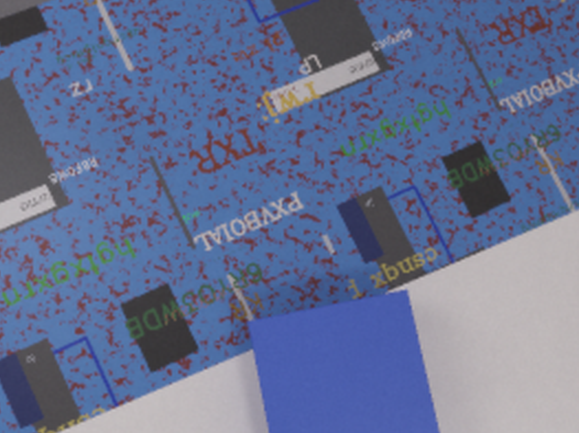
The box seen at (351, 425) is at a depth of 328 mm.
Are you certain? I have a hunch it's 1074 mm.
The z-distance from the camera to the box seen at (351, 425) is 328 mm.
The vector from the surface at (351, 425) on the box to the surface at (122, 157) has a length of 250 mm.
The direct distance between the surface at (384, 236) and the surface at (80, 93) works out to 246 mm.
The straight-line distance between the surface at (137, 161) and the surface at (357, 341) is 207 mm.
